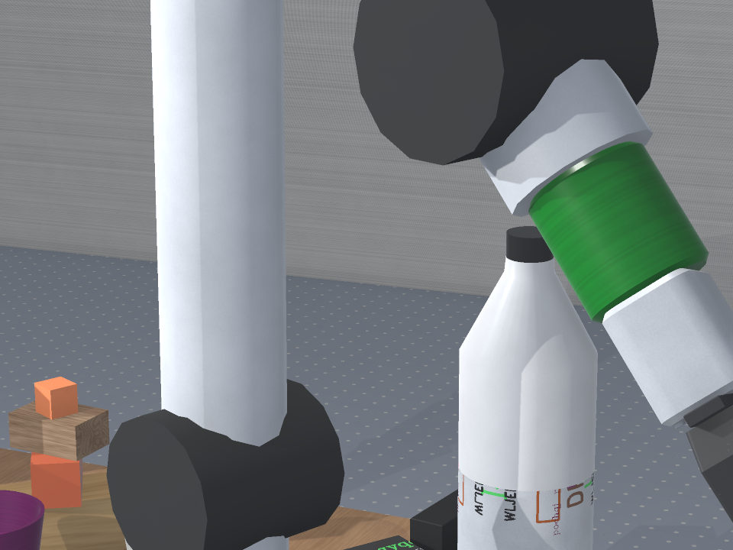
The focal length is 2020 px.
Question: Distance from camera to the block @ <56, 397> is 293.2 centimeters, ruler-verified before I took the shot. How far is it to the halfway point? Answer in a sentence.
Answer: Going by the figure you gave, it's 146.6 centimeters.

